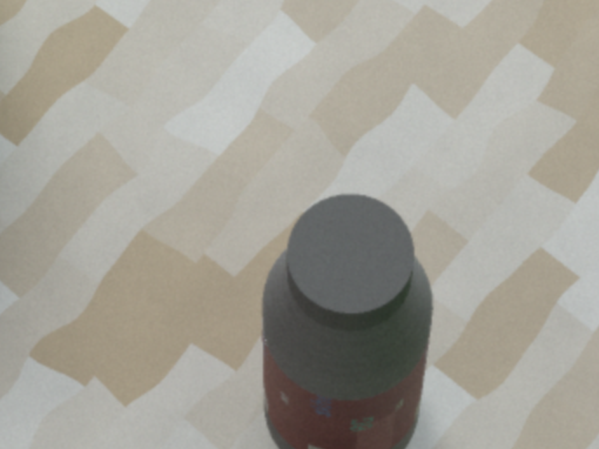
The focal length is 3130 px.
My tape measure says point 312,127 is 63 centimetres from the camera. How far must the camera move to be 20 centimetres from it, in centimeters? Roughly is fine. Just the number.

43

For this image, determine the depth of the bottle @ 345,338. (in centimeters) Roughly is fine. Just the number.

54

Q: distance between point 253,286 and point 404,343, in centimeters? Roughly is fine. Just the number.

8

